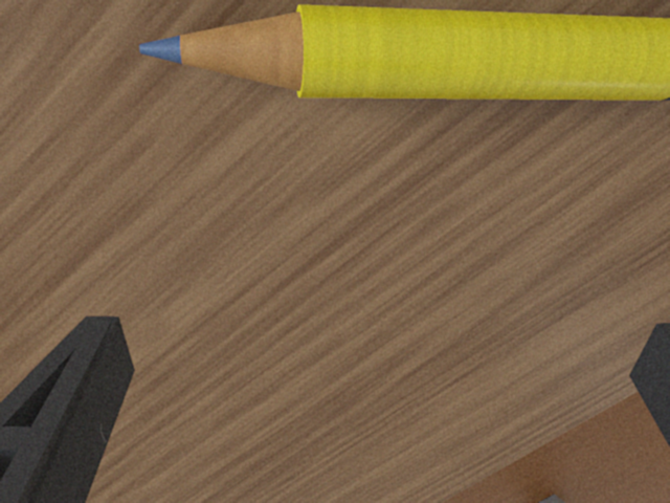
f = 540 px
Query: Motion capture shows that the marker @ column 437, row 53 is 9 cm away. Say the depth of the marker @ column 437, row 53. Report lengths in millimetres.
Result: 90 millimeters
